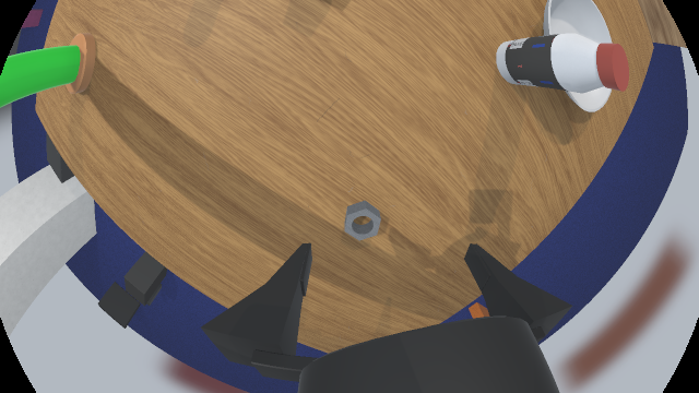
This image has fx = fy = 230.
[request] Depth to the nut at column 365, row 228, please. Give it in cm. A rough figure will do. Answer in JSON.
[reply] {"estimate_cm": 23}
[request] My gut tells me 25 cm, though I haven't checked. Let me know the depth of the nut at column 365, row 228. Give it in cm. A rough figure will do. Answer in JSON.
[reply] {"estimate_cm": 23}
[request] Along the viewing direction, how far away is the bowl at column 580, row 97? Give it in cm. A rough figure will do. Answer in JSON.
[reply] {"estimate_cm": 15}
